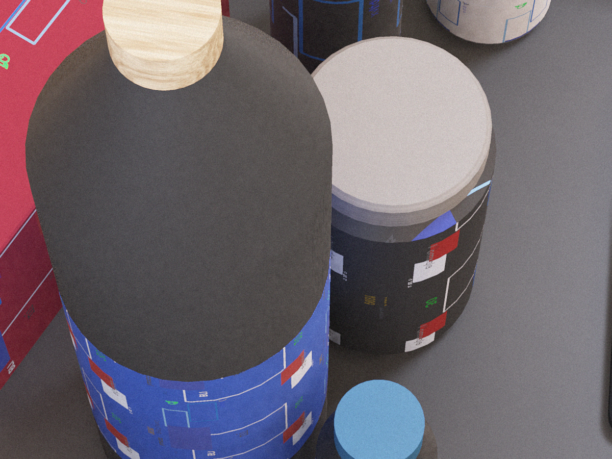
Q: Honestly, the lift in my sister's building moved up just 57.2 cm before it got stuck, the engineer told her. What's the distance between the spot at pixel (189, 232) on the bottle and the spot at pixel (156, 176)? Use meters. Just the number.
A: 0.021
